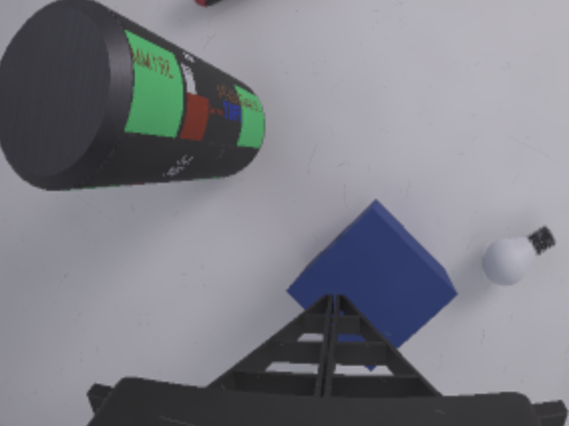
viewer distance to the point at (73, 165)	10.9 centimetres
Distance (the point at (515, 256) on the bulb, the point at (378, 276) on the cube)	6.9 centimetres
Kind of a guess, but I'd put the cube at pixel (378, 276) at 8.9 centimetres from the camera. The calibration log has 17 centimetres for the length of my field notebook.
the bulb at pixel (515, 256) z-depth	19.1 centimetres
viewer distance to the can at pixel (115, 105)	10.6 centimetres
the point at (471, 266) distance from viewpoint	21.7 centimetres
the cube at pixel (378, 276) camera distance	17.9 centimetres
